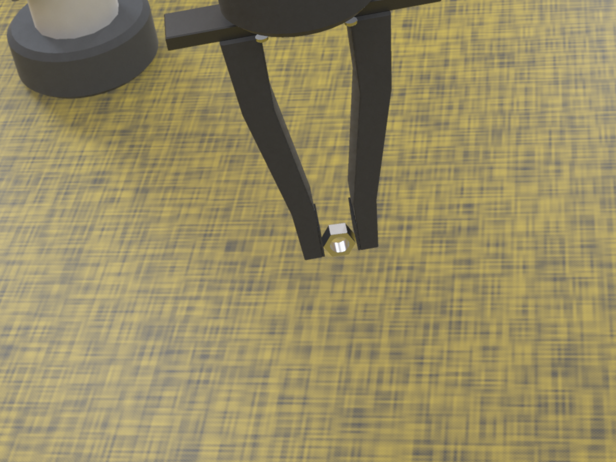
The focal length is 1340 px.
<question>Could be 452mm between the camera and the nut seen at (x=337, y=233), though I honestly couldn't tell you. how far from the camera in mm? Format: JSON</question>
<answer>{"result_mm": 590}</answer>
